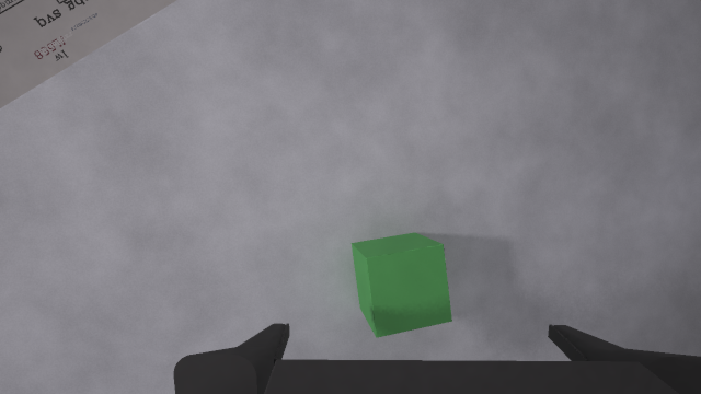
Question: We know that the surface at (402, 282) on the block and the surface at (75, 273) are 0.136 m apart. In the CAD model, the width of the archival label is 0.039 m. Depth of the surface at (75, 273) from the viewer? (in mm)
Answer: 143 mm

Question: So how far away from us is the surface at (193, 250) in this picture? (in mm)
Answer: 151 mm

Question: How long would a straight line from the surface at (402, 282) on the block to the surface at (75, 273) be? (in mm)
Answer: 136 mm

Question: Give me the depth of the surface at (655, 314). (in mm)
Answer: 196 mm

